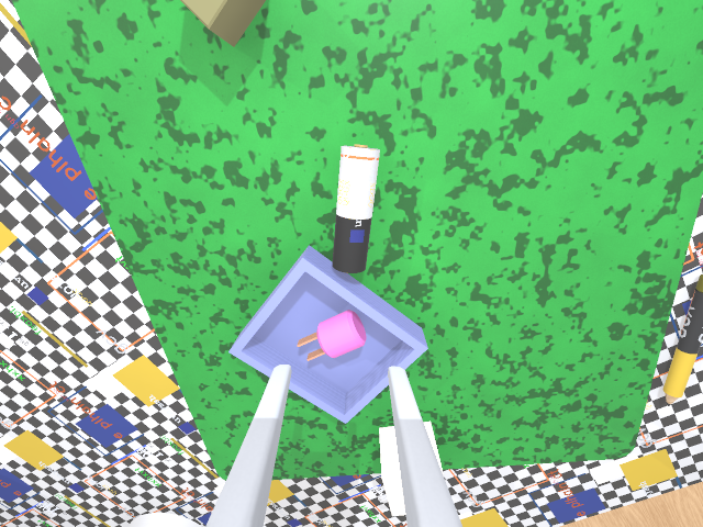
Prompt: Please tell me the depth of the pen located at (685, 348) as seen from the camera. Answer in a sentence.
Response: The camera sees the pen located at (685, 348) at a depth of 211 millimeters.

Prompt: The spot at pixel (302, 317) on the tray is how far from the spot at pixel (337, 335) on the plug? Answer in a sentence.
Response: The direct distance between the spot at pixel (337, 335) on the plug and the spot at pixel (302, 317) on the tray works out to 35 millimeters.

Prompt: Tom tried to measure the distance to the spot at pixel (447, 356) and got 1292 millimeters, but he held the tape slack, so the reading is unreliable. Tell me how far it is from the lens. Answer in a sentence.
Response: The distance from the camera to the spot at pixel (447, 356) is 229 millimeters.

